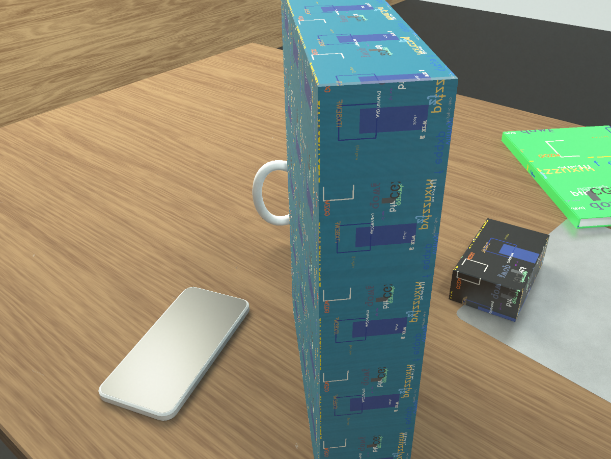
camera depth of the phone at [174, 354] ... 50 cm
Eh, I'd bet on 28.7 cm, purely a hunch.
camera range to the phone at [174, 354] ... 50 cm
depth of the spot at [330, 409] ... 34.3 cm
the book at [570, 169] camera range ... 74.2 cm
